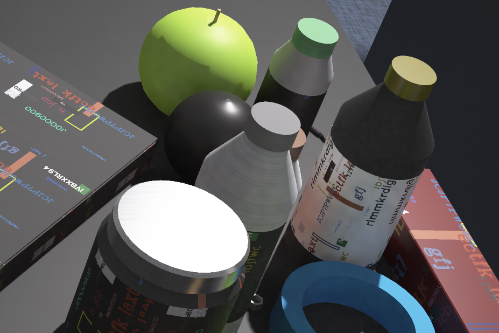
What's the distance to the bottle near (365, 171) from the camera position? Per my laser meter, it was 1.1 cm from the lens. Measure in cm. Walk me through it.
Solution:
1.1 cm can't be right, so I'll go by the picture.
Physical size: about 14.6 cm
Edges: (327, 260), (418, 59)
Apparent size = sqrt((418 - 327)^2 + (260 - 59)^2) = 221 px
Focal length: about 1690 px
Depth = focal length * physical size / apparent size = 1690 * 14.6 / 221 = 111.6 cm
